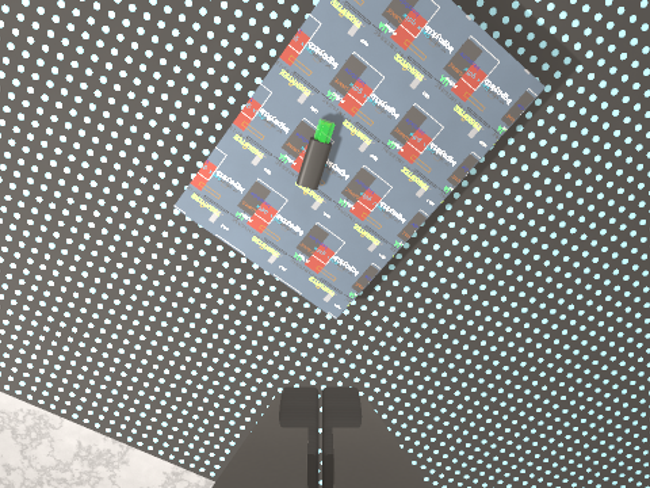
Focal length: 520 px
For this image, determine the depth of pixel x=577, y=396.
Depth: 53.4 cm.

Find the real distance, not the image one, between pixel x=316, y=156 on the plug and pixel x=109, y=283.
The distance is about 23.3 cm.

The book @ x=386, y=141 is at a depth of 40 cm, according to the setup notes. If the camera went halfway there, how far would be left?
Going by the figure you gave, it's 20 cm.

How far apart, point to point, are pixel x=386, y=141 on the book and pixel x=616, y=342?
It comes to 31.2 cm.

